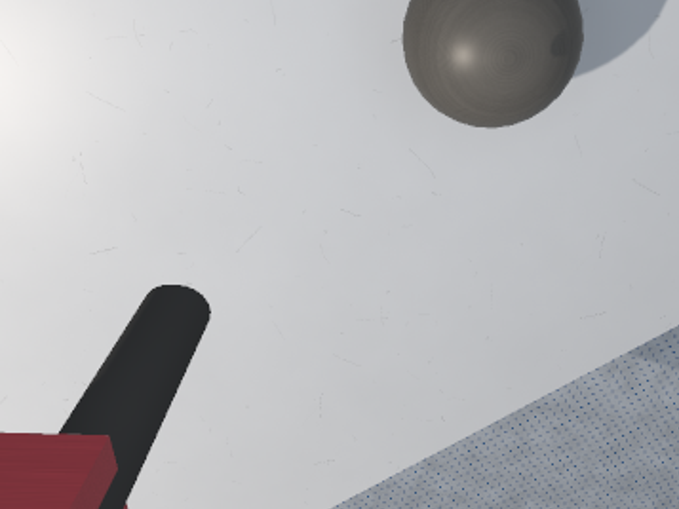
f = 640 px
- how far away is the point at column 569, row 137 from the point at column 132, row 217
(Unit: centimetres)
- approx 20.9 cm
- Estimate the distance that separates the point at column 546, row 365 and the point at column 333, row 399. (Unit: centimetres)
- Estimated: 12 cm.
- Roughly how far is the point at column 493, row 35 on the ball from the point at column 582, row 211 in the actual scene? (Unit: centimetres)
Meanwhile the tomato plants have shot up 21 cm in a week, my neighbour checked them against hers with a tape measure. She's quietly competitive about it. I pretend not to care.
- Around 13.3 cm.
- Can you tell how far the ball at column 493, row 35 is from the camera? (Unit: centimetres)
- Its depth is about 20.1 cm.
